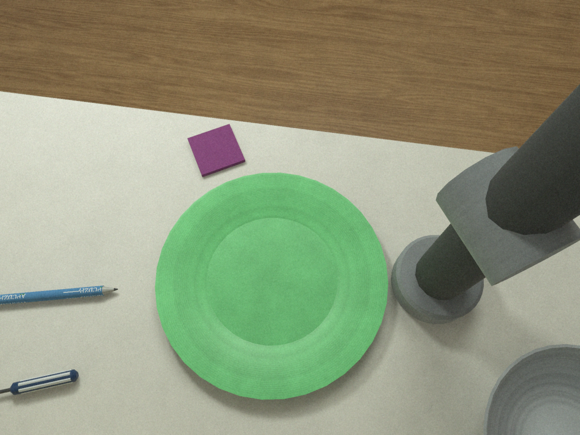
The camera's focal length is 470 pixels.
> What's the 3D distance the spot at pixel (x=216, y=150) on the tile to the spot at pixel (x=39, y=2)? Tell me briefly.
Somewhere around 139 cm.
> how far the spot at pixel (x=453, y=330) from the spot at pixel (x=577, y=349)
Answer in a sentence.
I'd say 12 cm.
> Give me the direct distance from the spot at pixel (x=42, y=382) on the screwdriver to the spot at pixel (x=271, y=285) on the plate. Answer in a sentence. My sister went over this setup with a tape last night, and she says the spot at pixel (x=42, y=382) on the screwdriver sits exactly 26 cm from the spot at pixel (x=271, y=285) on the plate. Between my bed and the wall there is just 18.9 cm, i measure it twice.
I'll go with the given 26 cm.
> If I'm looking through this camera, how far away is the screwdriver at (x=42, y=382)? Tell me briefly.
Depth: 49.1 cm.
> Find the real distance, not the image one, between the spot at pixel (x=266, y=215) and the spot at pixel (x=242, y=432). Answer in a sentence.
I get 24.2 cm.
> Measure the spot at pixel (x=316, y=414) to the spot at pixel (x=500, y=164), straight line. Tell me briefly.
Straight line: 31.6 cm.
